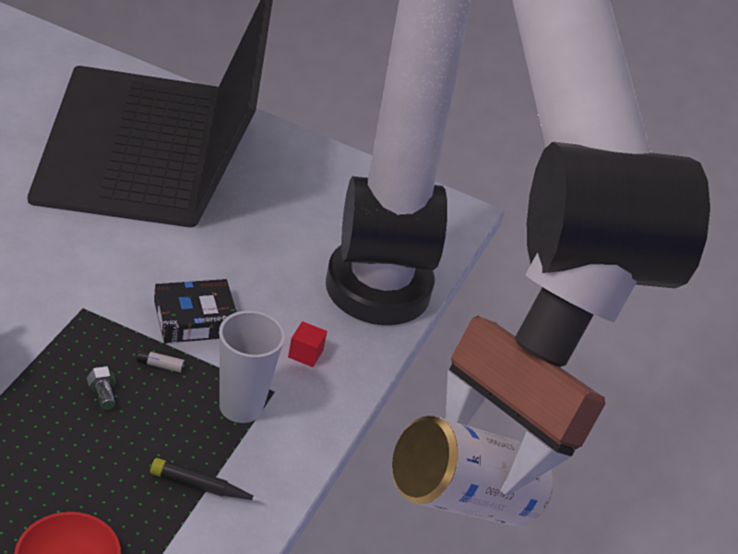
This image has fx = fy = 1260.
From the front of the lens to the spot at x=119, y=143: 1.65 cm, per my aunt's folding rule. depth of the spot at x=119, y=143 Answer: It looks closer to 1.65 m, so I'd double-check that 1.65 cm.
